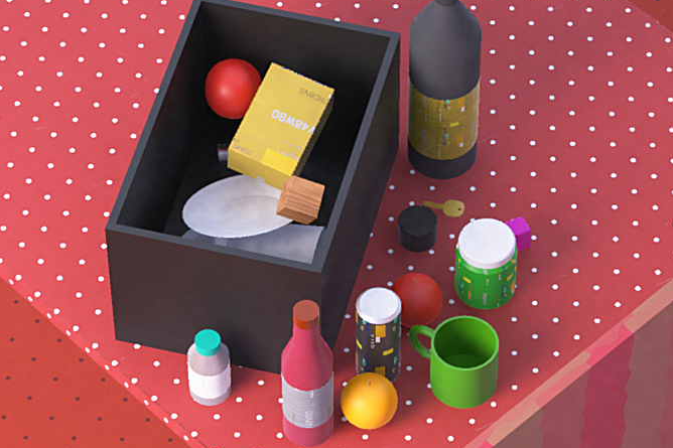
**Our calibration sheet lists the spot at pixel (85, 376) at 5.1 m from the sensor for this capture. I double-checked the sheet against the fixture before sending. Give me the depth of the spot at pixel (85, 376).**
5.1 m

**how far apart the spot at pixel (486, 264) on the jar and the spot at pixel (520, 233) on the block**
0.12 m

